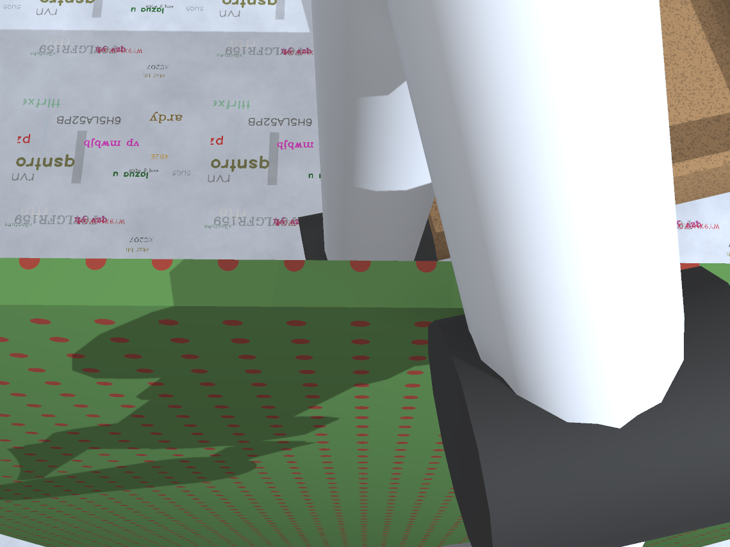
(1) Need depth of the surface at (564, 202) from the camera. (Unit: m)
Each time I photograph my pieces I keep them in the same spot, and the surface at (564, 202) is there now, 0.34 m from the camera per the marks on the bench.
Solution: 0.34 m
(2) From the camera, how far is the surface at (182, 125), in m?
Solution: about 1.356 m
